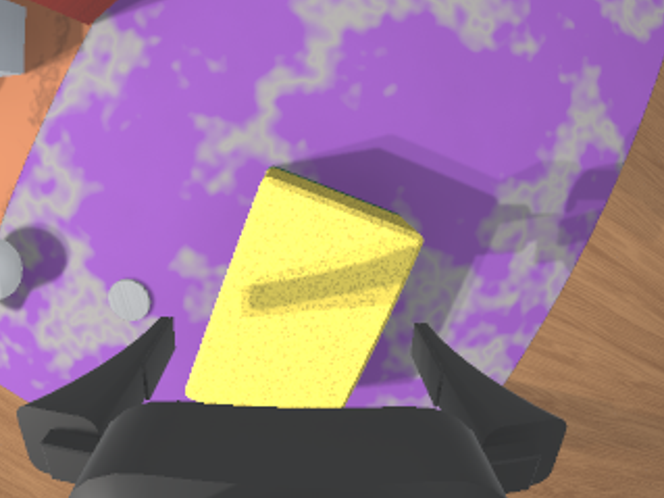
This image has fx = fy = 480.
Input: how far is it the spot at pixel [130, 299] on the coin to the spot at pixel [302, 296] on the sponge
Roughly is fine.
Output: Around 0.09 m.
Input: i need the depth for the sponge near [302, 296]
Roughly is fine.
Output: Around 0.17 m.
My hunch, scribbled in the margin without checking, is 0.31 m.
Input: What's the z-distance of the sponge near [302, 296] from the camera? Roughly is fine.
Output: Around 0.17 m.
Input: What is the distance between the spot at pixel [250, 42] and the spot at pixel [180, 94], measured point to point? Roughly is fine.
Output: Around 0.04 m.
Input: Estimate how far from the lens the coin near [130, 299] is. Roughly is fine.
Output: Around 0.21 m.
